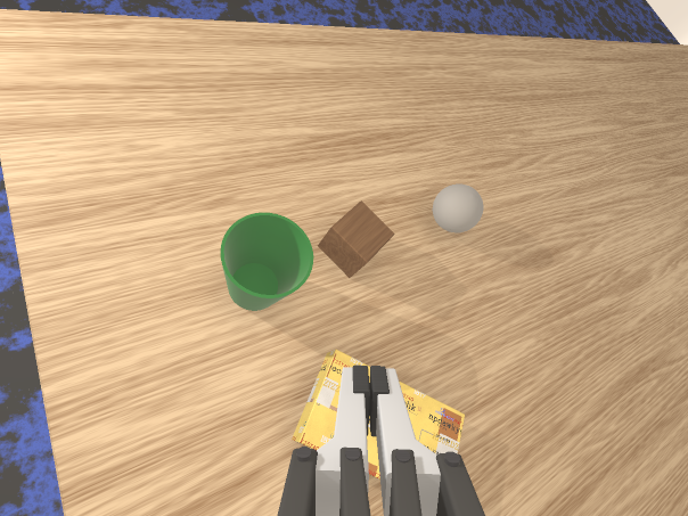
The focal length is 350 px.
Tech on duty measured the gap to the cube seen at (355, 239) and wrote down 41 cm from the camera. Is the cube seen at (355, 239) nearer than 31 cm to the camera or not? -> No
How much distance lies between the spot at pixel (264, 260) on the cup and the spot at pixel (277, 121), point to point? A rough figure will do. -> 22 cm
